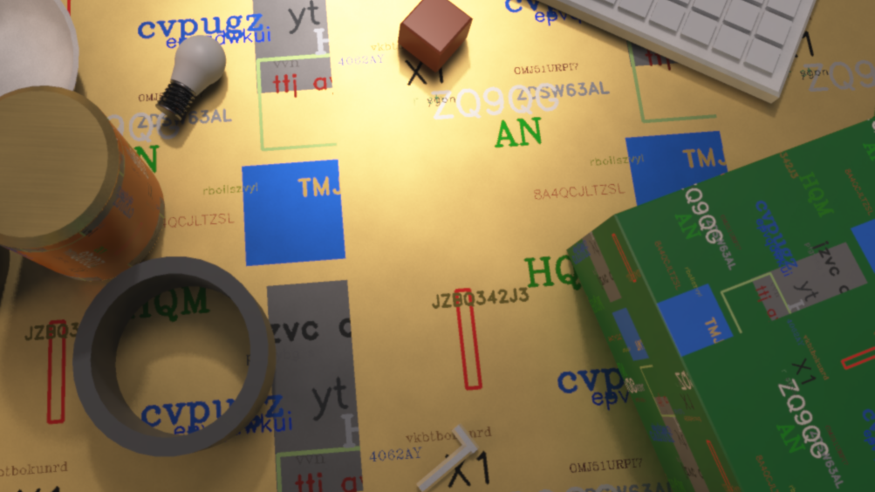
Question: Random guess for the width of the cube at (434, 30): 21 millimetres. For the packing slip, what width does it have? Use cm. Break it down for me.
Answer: Distance ≈ 50.0 cm
Edges: (411, 12), (457, 48)
Size in pixels = √((457 − 411)² + (48 − 12)²) = 58 px
Focal length ≈ 900 px
True size = distance × size in pixels ÷ focal length = 50.0 × 58 ÷ 900 = 3.2 cm
